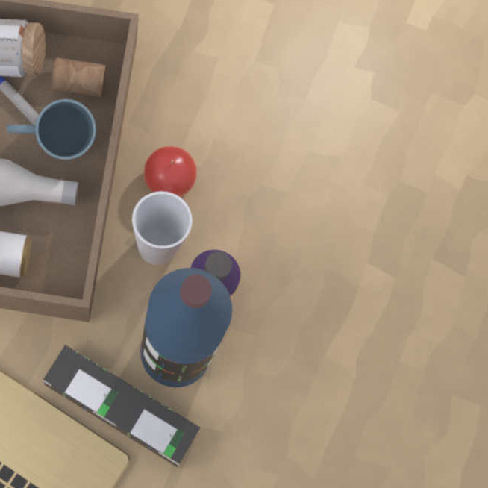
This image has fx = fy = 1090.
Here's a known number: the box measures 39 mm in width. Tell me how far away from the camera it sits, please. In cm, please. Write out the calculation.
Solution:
Real size = 3.9 cm (from the question)
Edge pixels: (109, 425), (133, 386)
Size in the image = sqrt((133 - 109)^2 + (425 - 386)^2) = 46 px
Depth = focal length * real size / size in the image = 1090 * 3.9 / 46 = 92.4 cm
